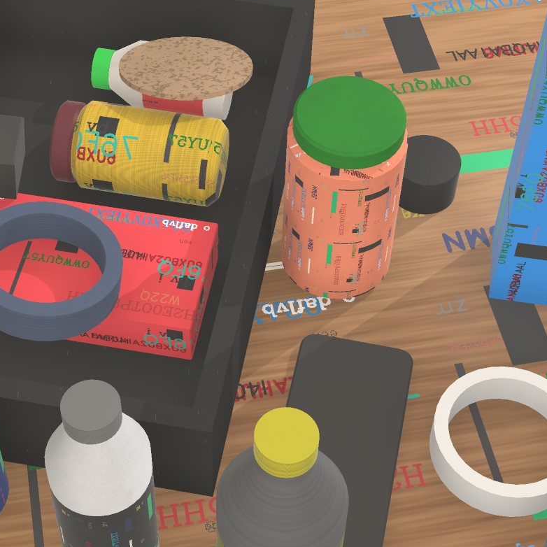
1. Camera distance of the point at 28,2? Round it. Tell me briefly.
Close to 1.01 meters.
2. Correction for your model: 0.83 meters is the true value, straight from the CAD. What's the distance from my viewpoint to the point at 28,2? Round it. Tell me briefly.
The camera is 0.83 meters from the point at 28,2.
